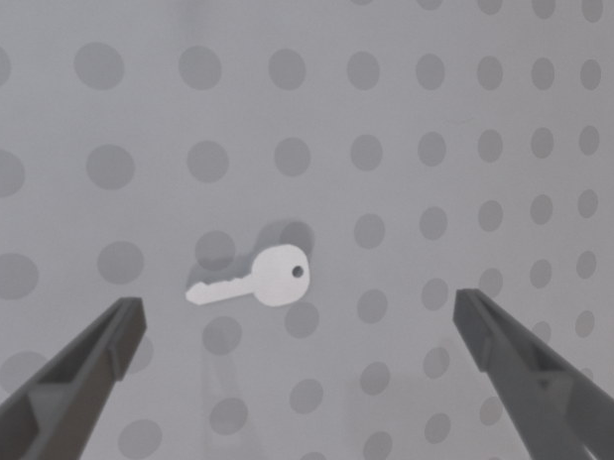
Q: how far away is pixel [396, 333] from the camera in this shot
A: Somewhere near 6.5 in.
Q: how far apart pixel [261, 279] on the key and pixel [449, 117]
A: 3.4 in
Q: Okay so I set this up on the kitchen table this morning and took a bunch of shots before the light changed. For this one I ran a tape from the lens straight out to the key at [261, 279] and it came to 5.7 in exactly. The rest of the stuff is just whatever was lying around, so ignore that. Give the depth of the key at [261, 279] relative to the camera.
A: It's 5.7 in.
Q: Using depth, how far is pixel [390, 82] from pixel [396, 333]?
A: It comes to 3.5 in.
